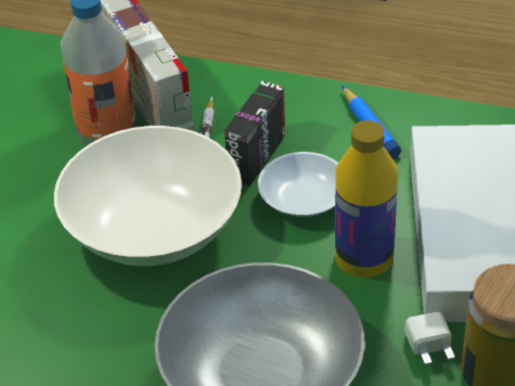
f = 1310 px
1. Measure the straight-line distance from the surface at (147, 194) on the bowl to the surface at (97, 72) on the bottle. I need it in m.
Approximately 0.14 meters
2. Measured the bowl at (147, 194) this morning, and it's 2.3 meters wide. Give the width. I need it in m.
About 0.18 meters, going by the photo. Is 2.3 meters a typo?
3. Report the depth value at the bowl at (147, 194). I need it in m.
Approximately 1.37 meters
